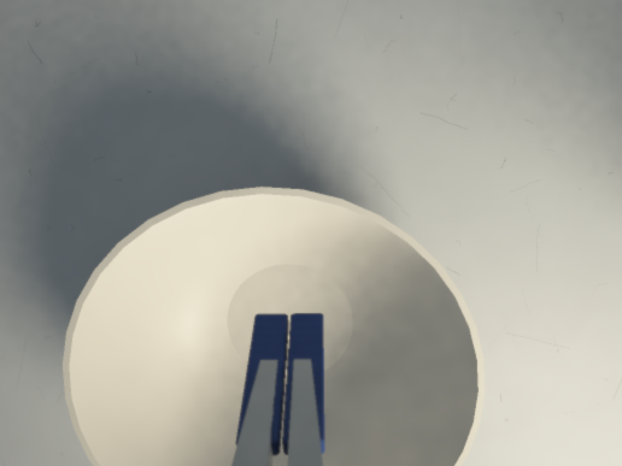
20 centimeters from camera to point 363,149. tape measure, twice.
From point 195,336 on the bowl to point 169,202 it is 7.1 centimeters.
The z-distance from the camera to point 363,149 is 20 centimeters.
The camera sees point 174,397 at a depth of 21.5 centimeters.
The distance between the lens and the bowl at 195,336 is 22.2 centimeters.
